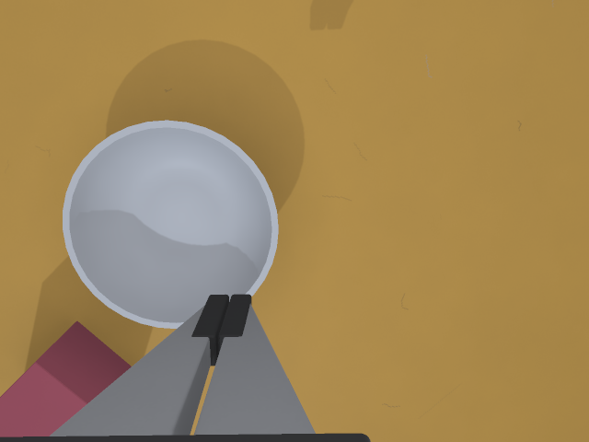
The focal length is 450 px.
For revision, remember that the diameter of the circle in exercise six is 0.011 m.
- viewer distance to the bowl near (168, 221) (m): 0.227
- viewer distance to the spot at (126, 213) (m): 0.223
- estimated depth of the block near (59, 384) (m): 0.199
